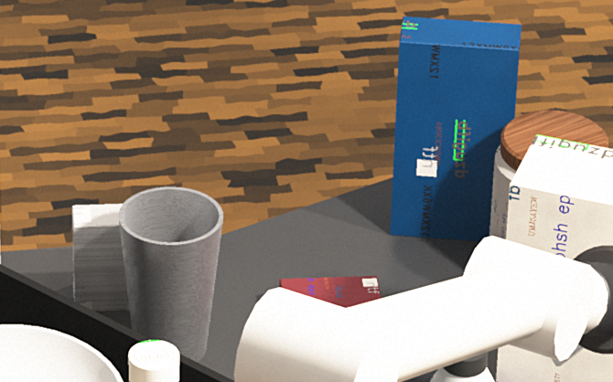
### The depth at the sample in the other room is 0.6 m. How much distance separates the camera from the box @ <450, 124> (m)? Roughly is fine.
2.5 m

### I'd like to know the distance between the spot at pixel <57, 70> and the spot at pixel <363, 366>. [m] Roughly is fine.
2.5 m

